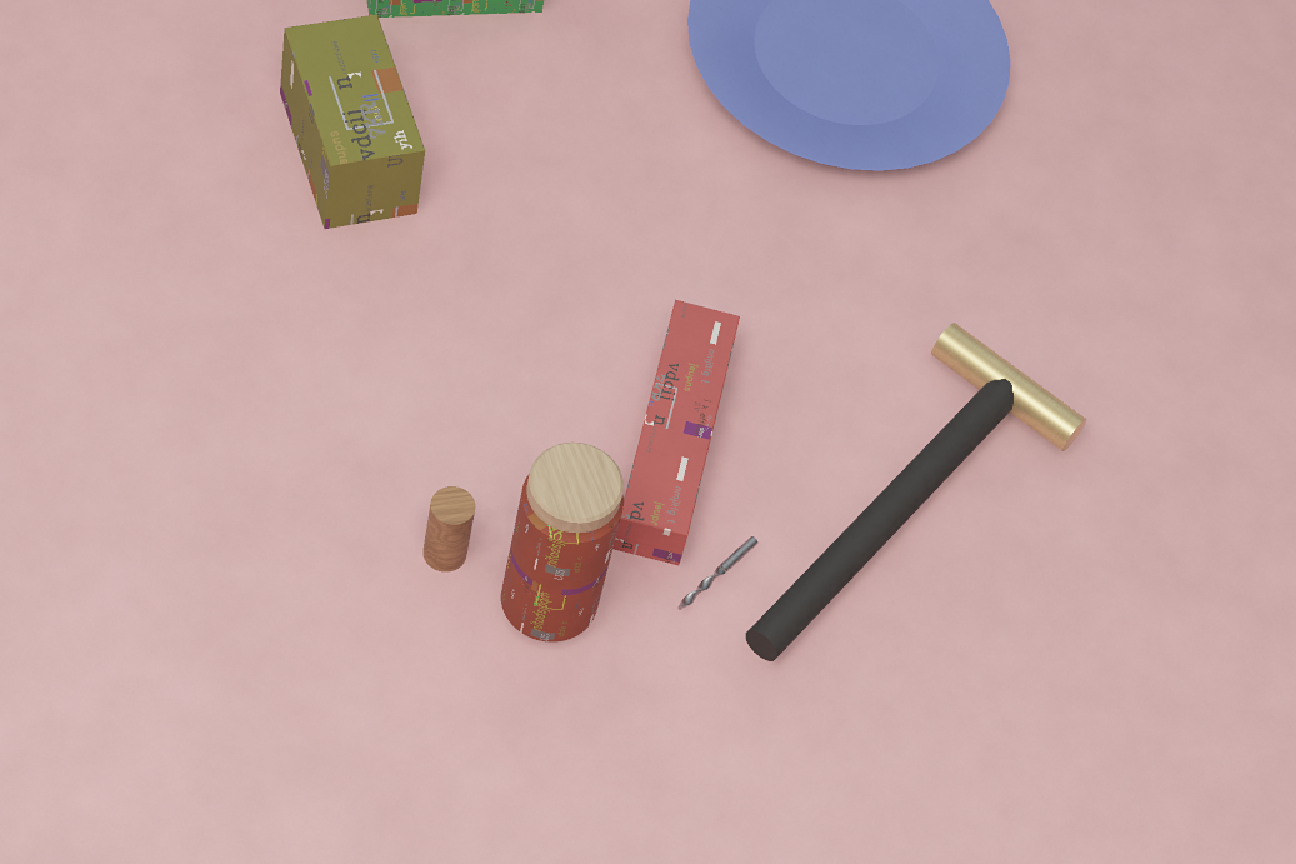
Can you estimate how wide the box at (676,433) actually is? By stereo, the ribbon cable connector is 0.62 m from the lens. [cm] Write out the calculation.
Distance ~ 190.2 cm
Edge pixels: (643, 424), (710, 441)
Span in pixels = sqrt((710 - 643)**2 + (441 - 424)**2) = 69 px
Focal length ~ 3010 px
Actual span = distance * span in pixels / focal length = 190.2 * 69 / 3010 = 4.4 cm
